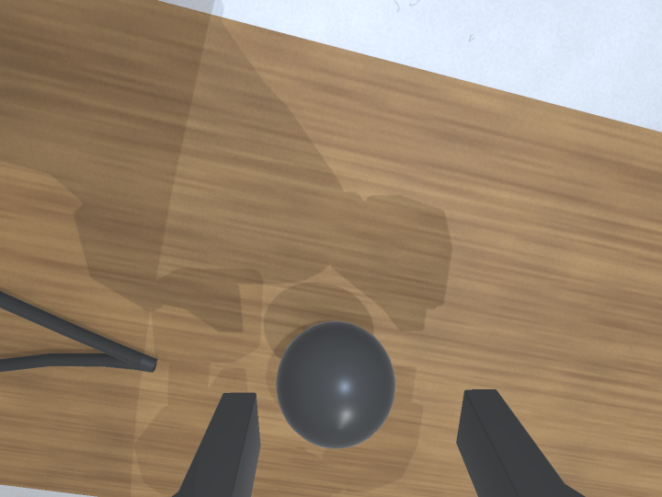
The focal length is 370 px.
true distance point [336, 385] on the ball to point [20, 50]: 13 cm.
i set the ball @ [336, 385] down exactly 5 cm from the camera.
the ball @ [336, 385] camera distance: 5 cm.
